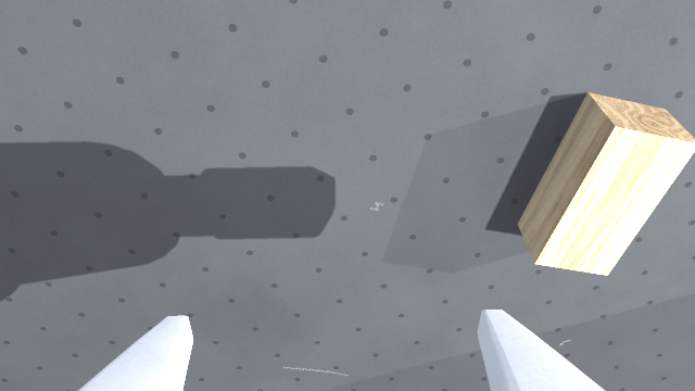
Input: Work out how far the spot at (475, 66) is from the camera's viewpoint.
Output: 14.4 centimetres
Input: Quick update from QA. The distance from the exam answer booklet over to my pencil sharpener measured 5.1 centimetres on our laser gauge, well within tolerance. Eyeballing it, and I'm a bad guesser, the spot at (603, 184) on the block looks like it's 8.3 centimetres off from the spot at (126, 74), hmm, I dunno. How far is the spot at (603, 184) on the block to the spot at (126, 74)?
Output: 12.2 centimetres
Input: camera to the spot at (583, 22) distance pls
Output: 13.8 centimetres
